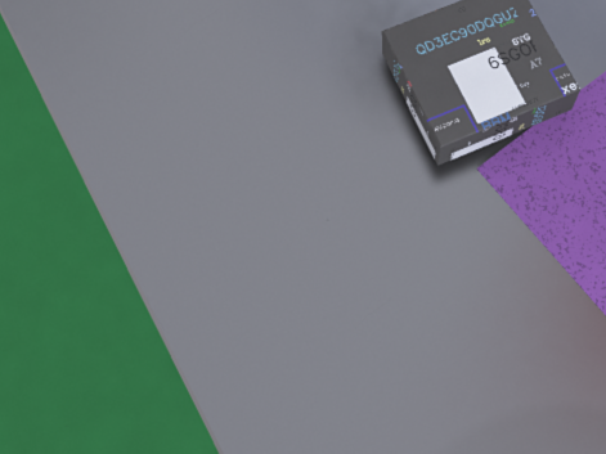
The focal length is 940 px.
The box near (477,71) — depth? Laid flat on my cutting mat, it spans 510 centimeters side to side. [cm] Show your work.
510 centimeters can't be right, so I'll go by the picture.
Actual span ≈ 8.4 cm
Endpoints: (405, 100), (549, 40)
Apparent span = √((549 − 405)² + (100 − 40)²) = 156 px
Depth = focal length × actual span / apparent span = 940 × 8.4 / 156 = 50.6 cm
